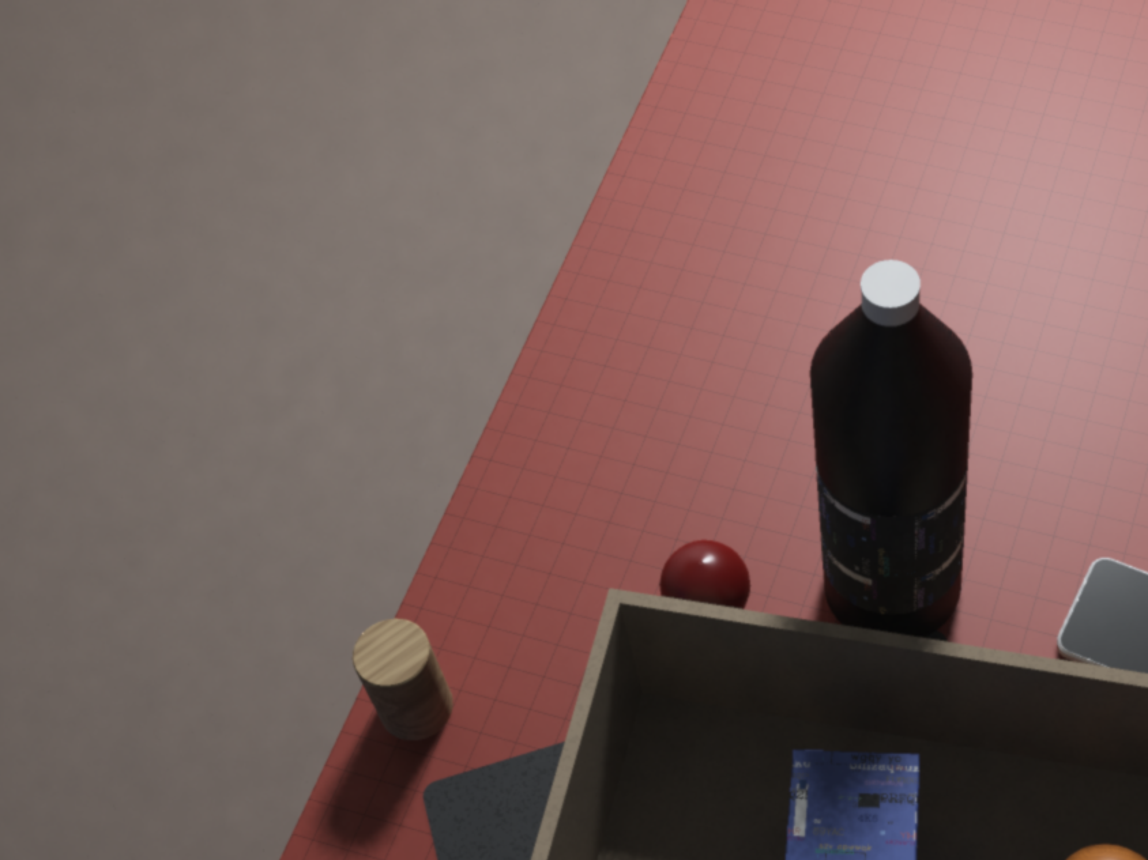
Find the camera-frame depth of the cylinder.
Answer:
116.4 centimeters
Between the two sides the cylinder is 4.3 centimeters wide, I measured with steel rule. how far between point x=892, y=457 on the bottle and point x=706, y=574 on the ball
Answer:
19.7 centimeters
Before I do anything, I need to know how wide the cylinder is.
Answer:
4.3 centimeters
